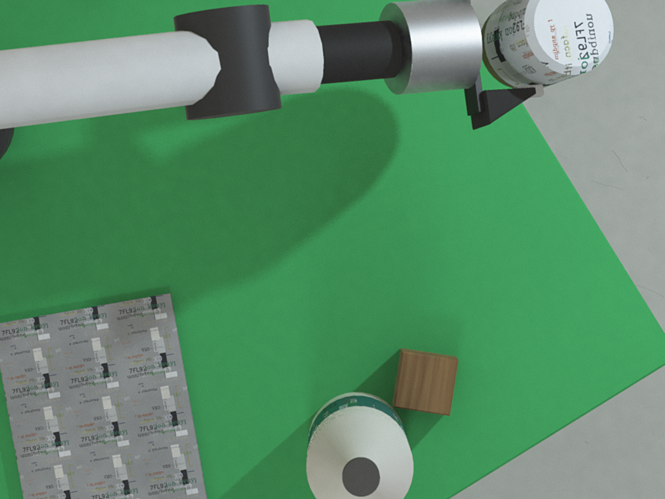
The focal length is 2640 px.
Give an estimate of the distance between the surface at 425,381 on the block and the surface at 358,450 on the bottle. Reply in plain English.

It comes to 24 cm.

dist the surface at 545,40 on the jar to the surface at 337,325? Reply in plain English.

Approximately 40 cm.

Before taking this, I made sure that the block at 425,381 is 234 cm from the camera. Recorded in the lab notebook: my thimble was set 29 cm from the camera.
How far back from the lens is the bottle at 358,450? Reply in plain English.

It's 211 cm away.

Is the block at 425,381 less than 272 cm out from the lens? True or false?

True.

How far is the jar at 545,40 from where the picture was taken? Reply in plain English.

The camera is 212 cm from the jar at 545,40.

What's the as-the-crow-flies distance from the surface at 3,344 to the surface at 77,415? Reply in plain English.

I get 9 cm.

